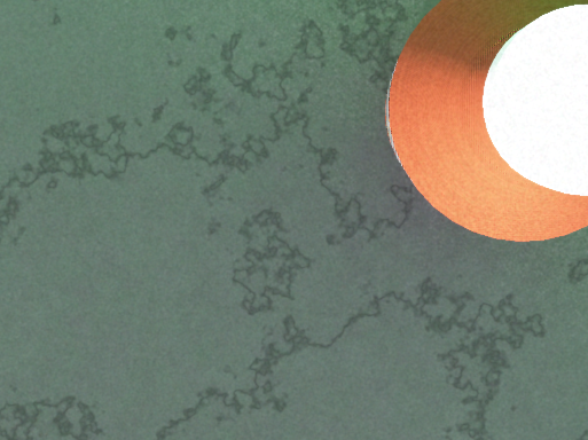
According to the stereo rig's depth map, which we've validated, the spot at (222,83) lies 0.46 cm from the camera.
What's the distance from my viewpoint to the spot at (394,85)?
0.315 m
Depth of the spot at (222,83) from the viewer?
I think there's been a mix-up: it looks like 0.457 m, not 0.46 cm.
